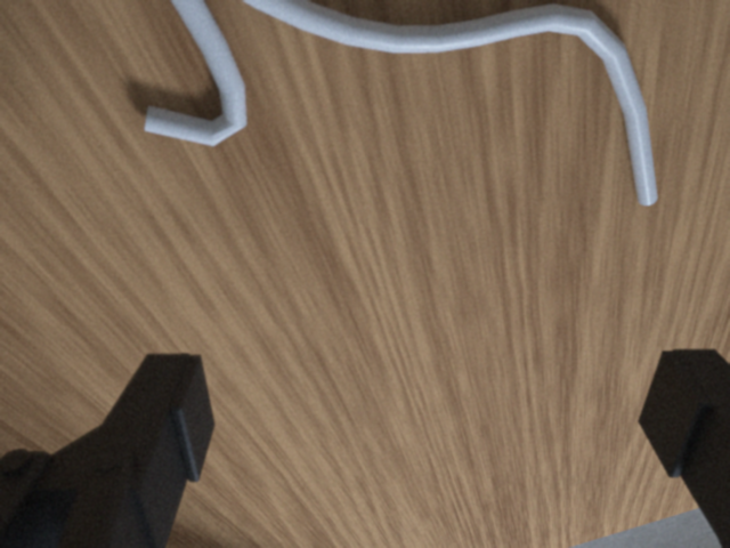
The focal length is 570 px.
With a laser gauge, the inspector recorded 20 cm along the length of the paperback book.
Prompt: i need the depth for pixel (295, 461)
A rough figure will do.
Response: 25 cm

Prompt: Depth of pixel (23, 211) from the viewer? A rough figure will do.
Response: 14 cm

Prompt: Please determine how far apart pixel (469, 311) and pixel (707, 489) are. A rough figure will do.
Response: 10 cm

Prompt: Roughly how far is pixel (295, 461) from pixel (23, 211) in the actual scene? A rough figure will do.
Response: 15 cm

